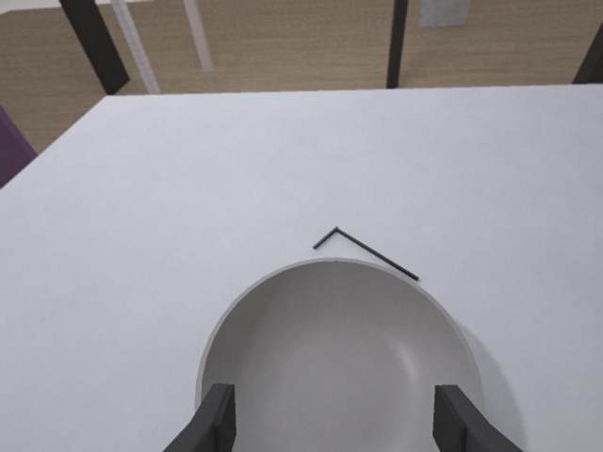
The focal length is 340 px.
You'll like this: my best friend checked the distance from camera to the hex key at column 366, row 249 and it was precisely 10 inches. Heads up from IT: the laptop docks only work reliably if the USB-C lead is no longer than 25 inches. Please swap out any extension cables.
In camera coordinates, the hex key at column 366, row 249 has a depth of 10 inches.
